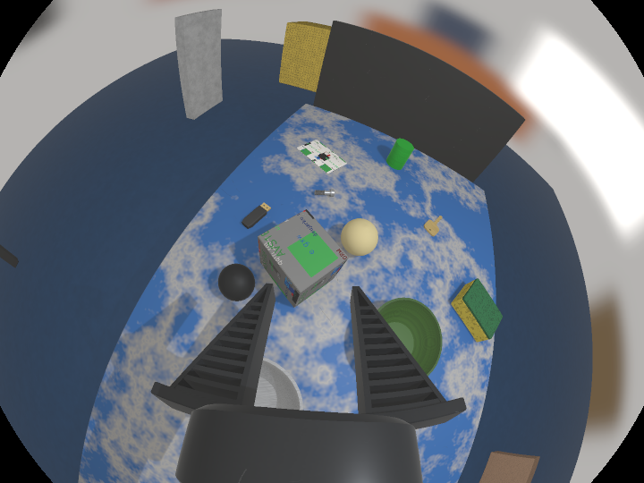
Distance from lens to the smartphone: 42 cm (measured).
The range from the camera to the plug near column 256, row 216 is 30 cm.
